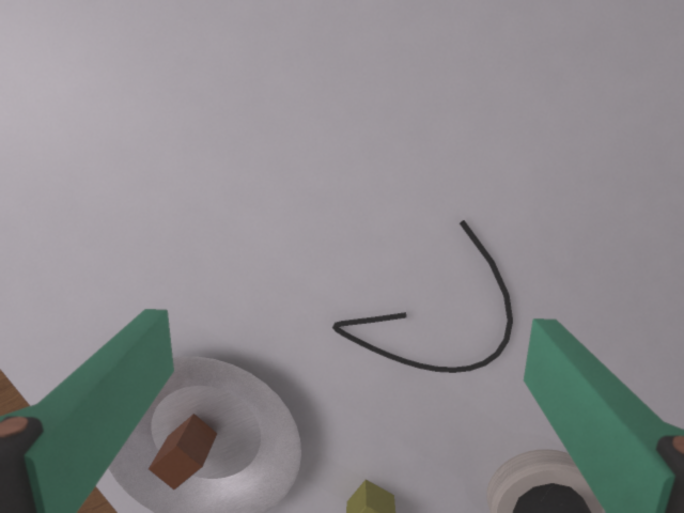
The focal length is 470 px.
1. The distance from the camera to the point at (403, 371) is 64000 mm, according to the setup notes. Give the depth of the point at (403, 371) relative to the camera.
I think there's been a mix-up: it looks like 367 mm, not 64000 mm.
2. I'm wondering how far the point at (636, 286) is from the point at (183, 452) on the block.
354 mm
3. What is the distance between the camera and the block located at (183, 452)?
346 mm
